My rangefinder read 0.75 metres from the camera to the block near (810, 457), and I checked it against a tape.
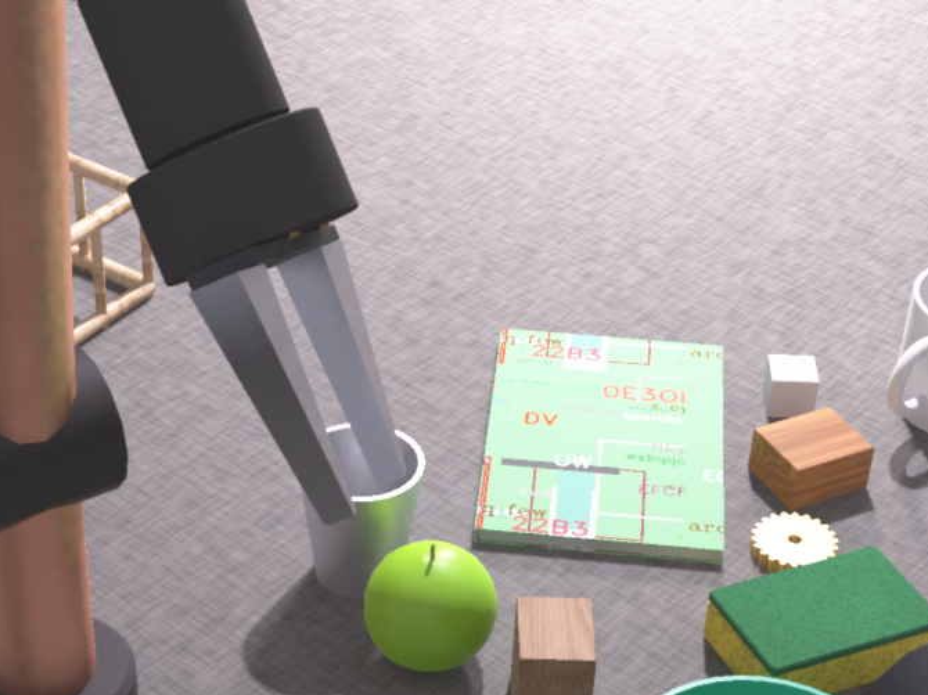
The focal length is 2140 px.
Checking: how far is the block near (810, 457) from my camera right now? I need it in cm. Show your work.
Depth = 75.0 cm (your figure)
There's nothing to calculate: the depth is 75.0 cm.
